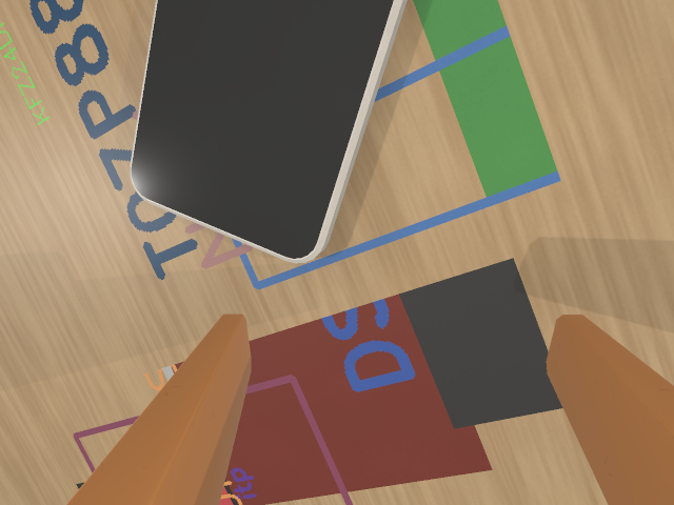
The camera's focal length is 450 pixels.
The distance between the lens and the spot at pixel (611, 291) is 12.7 centimetres.
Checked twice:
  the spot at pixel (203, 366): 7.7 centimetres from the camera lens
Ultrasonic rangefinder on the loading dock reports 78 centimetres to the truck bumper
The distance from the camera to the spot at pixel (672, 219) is 11.9 centimetres.
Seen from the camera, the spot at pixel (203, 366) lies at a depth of 7.7 centimetres.
